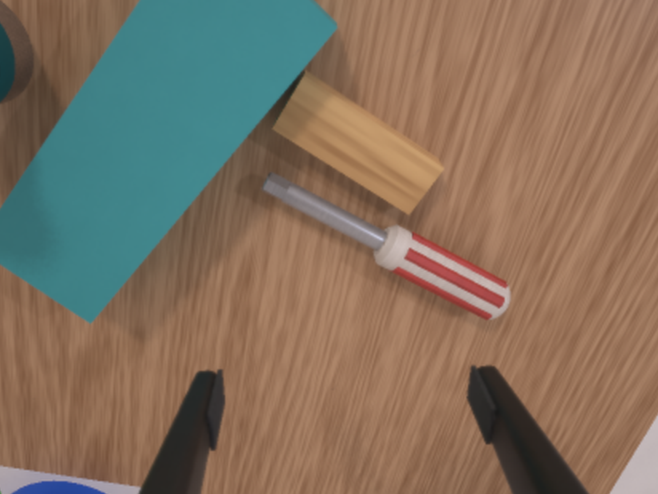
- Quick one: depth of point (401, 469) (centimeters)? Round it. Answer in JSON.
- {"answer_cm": 33}
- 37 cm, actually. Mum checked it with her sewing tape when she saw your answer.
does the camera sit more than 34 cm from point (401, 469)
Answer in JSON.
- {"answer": true}
